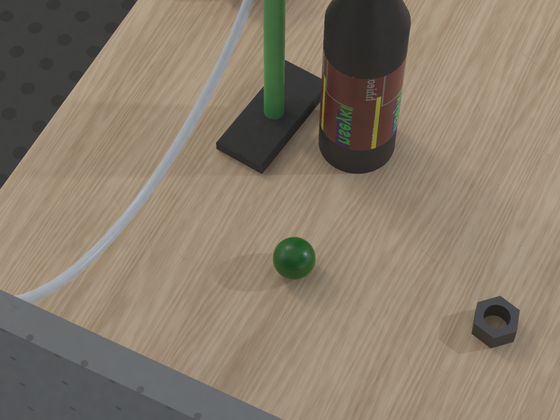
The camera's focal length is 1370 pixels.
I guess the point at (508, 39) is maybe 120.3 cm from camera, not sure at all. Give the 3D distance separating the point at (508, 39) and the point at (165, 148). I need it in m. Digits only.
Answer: 0.379
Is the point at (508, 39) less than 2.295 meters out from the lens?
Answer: yes
